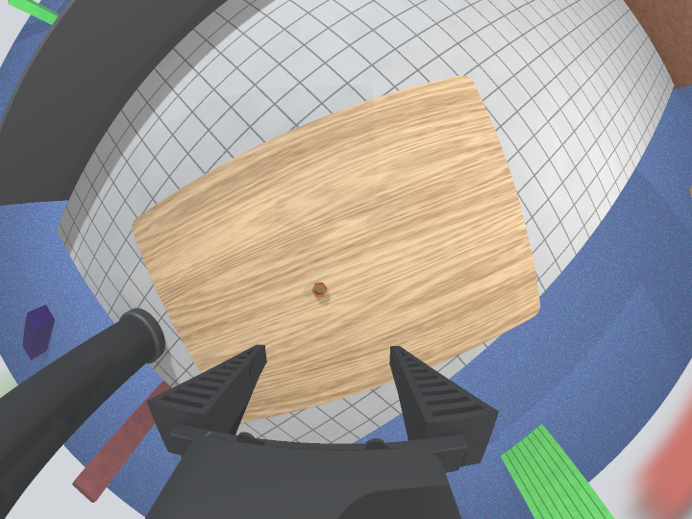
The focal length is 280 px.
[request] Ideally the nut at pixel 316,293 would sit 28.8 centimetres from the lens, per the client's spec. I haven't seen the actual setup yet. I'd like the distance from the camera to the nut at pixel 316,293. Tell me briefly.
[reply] Somewhere near 34 centimetres.
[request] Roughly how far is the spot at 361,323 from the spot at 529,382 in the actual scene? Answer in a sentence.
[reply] It comes to 171.8 centimetres.
